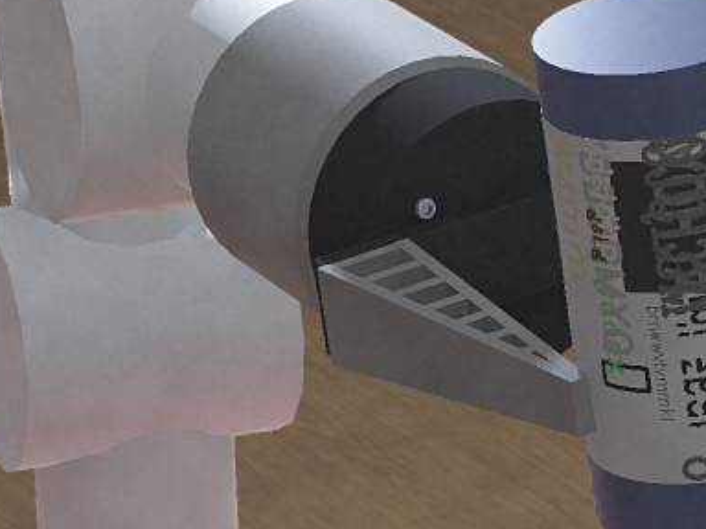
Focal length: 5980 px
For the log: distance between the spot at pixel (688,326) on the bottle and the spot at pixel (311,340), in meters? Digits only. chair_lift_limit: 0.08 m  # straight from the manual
2.95
